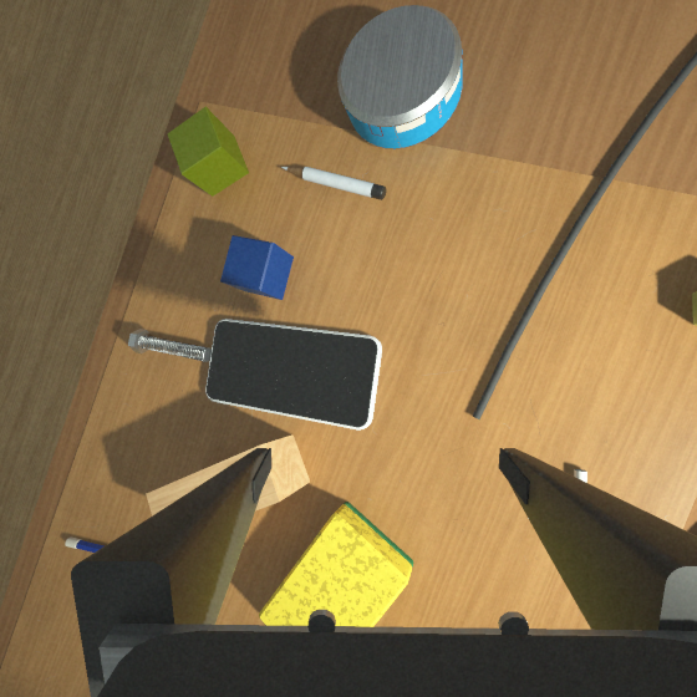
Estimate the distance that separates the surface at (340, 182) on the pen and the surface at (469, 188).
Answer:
around 95 mm
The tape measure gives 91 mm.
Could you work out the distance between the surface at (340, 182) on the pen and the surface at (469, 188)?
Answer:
91 mm
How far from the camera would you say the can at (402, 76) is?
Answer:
around 244 mm
